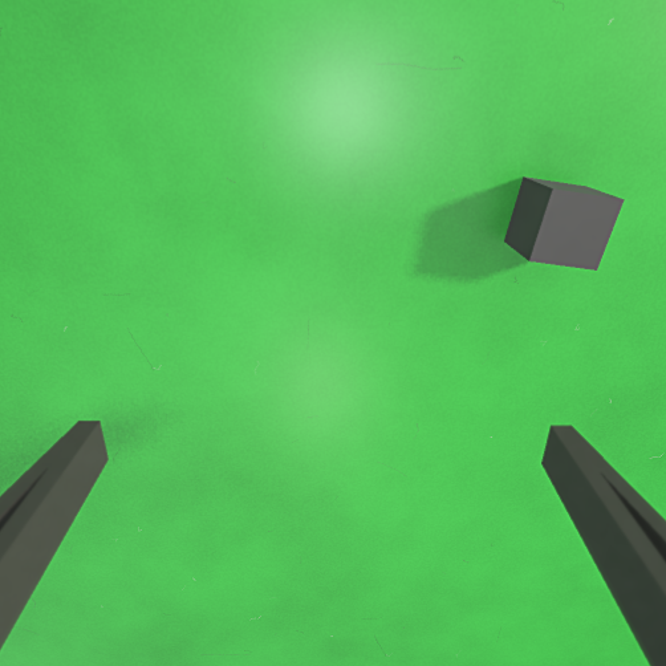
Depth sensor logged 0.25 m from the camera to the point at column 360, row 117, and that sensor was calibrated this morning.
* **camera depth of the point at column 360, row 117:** 0.25 m
